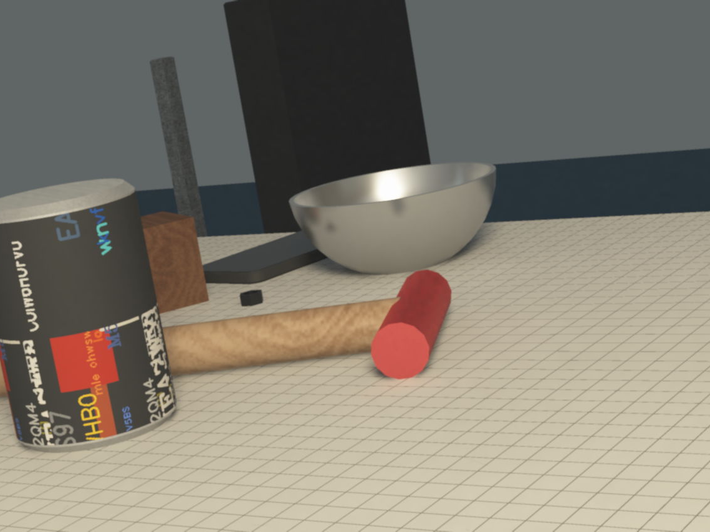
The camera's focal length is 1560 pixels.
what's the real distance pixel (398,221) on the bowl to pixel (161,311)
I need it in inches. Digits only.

6.2

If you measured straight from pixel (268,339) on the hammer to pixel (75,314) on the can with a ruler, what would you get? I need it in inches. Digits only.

4.9

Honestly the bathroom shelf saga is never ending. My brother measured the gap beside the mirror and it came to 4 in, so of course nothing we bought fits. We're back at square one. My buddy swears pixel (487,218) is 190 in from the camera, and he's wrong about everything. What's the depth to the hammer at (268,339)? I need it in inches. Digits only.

30.1

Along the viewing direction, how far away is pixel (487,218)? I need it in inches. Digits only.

188.8

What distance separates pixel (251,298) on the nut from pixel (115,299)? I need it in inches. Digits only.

9.9

